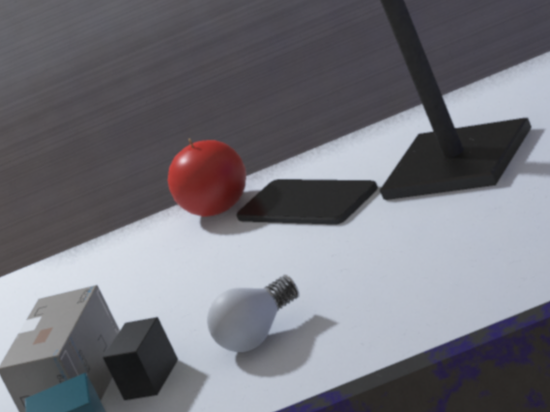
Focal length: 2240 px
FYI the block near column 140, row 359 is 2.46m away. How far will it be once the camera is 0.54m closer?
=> 1.92m
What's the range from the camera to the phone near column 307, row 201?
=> 2.74m
